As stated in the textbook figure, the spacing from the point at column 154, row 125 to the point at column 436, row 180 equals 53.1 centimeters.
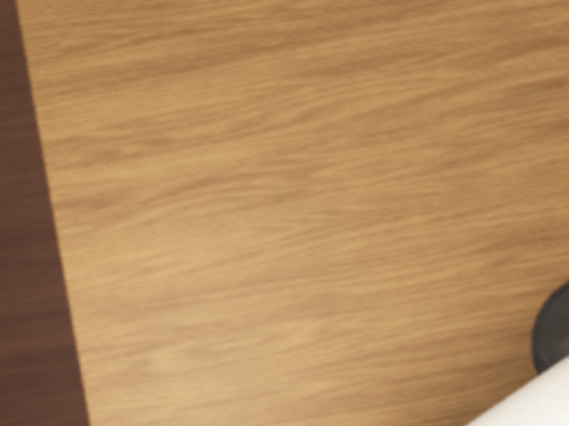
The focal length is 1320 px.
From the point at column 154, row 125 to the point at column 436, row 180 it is 53.1 centimeters.
